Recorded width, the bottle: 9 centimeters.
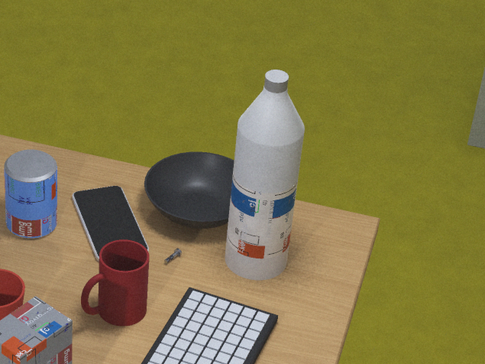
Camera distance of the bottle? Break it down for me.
Actual size ≈ 9.0 cm (given)
Endpoints: (233, 171), (298, 178)
Apparent size = √((298 − 233)² + (178 − 171)²) = 65 px
Focal length ≈ 1450 px
Depth = focal length × actual size ÷ apparent size = 1450 × 9.0 ÷ 65 = 200.8 cm
